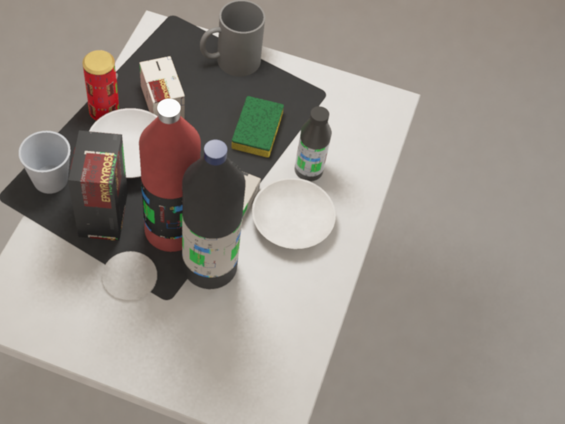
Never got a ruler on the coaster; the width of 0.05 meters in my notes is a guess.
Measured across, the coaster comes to 0.09 meters.
